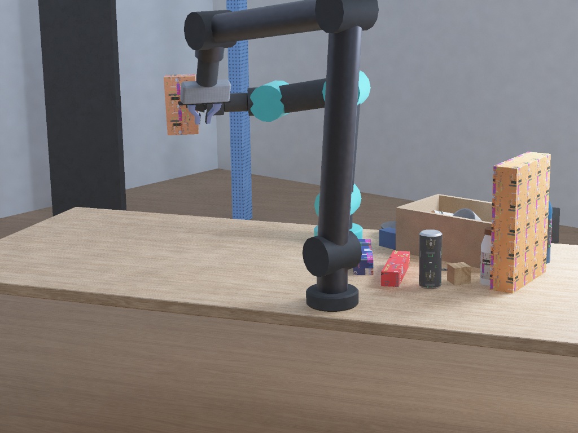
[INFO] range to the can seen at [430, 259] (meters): 2.64
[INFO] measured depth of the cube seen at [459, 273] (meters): 2.68
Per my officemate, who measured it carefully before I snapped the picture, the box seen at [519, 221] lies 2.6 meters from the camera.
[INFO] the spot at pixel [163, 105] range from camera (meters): 6.73
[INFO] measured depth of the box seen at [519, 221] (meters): 2.6
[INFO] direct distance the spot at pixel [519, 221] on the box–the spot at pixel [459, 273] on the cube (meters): 0.2
